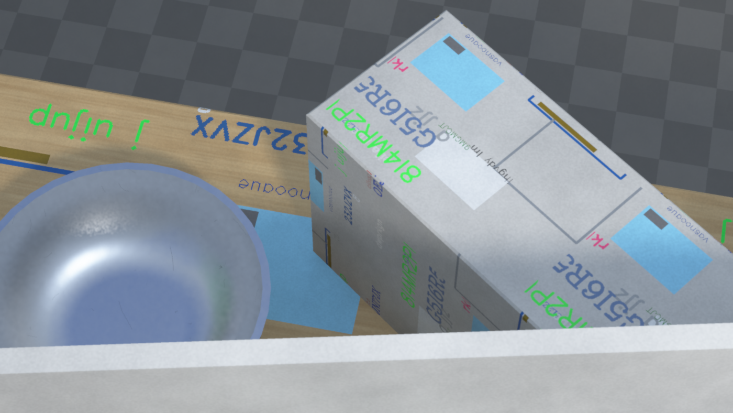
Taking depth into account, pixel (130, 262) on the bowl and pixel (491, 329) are 6.3 in apart.
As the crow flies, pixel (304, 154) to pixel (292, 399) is 8.9 in.
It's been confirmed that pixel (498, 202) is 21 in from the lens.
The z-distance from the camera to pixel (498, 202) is 21 in.
